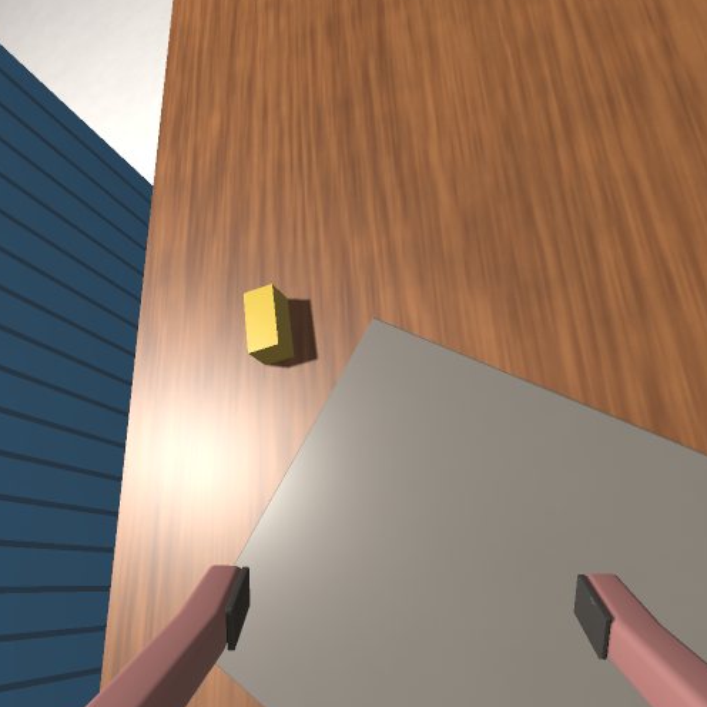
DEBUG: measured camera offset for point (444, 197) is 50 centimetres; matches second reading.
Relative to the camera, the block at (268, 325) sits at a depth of 48 centimetres.
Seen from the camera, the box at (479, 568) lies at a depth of 29 centimetres.
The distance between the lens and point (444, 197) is 50 centimetres.
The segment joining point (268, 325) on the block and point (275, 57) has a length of 35 centimetres.
